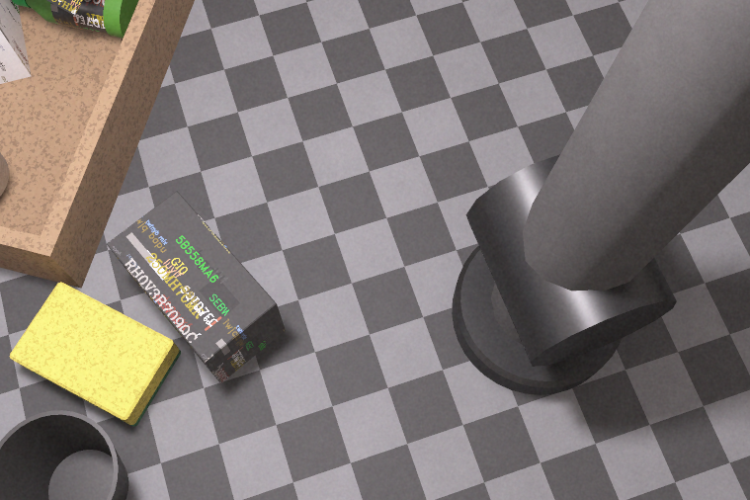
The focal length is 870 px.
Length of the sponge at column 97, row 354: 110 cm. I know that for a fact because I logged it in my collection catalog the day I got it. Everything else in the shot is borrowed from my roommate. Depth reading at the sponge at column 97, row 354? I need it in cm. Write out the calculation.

110 cm can't be right, so I'll go by the picture.
Real span ≈ 11.0 cm
Endpoints: (34, 318), (159, 387)
Apparent span = sqrt((159 - 34)^2 + (387 - 318)^2) = 143 px
Distance from the camera = focal length * real span / apparent span = 870 * 11.0 / 143 = 66.9 cm
